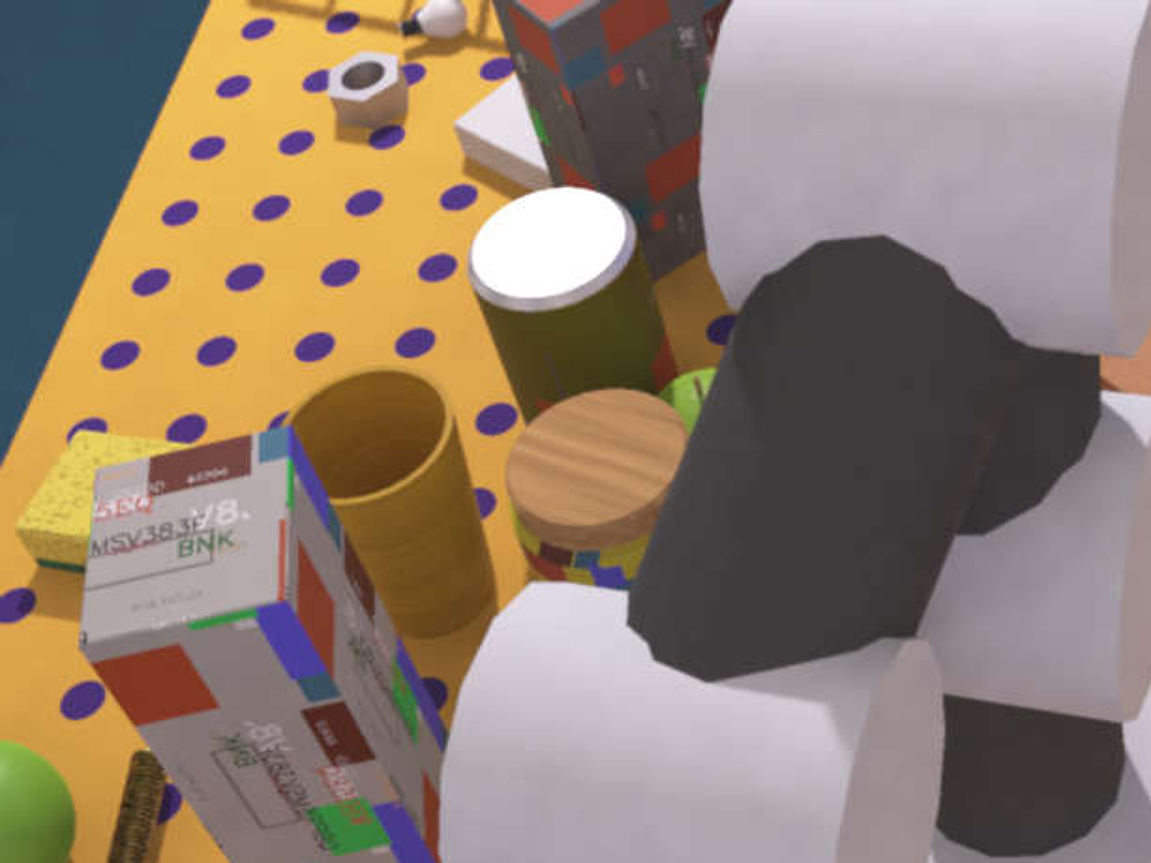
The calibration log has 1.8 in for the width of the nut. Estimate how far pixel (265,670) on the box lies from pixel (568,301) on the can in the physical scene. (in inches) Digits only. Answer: 11
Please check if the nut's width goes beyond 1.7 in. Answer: Yes
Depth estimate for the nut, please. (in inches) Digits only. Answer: 50
